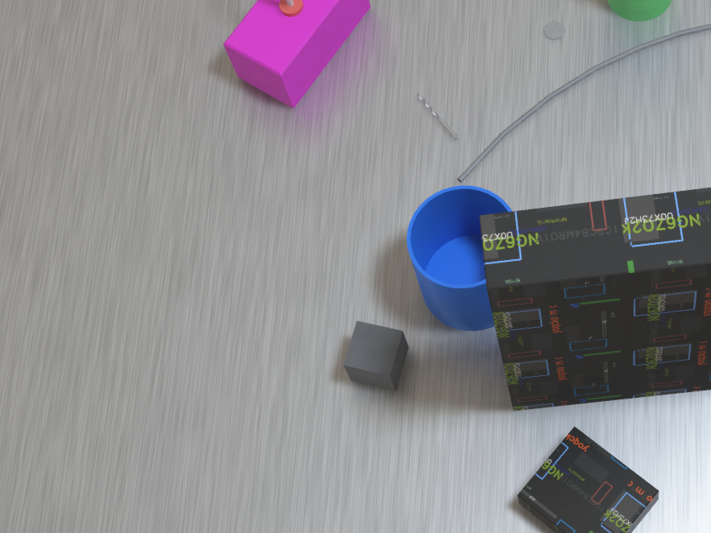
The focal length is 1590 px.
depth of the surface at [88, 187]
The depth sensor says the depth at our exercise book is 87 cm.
145.4 cm
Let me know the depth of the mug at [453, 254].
136.8 cm
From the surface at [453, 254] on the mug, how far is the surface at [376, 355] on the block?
12.4 cm
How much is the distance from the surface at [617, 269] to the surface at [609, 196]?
32.7 cm
